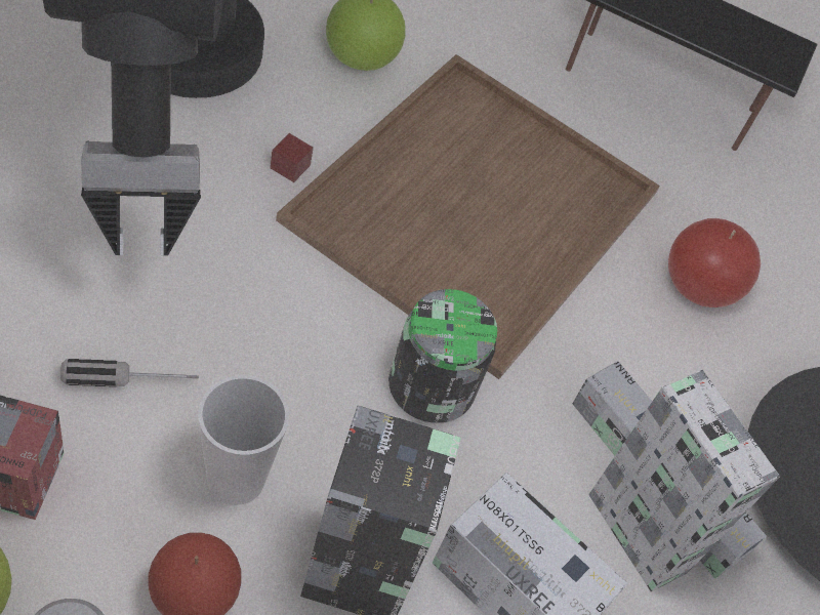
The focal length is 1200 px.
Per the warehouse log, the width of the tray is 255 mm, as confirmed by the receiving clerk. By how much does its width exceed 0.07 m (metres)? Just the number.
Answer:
0.185
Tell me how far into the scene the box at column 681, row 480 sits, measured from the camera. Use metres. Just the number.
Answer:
0.877
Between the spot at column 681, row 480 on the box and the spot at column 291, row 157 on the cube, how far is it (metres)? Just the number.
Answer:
0.476
